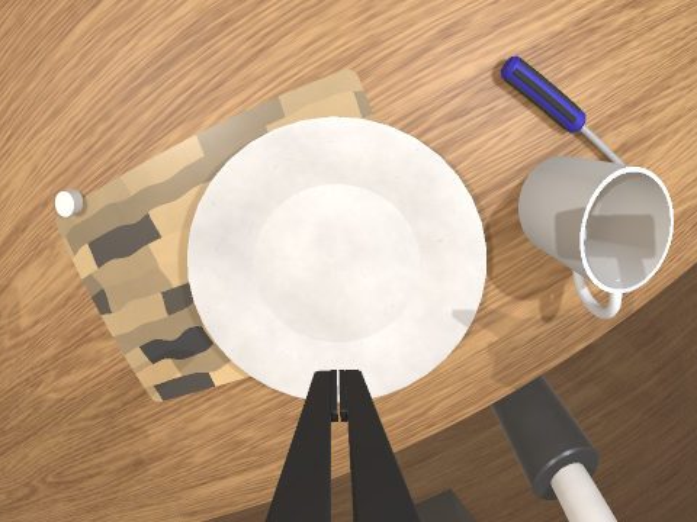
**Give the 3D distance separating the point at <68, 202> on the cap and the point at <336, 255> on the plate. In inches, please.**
Around 9.1 in

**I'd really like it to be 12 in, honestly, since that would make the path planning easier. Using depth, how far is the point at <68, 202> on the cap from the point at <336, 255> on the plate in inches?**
Around 9.1 in

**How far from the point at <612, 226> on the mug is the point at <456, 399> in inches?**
Around 8.2 in

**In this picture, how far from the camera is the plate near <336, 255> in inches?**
Around 12.3 in

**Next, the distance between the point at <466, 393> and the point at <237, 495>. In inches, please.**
Around 11 in

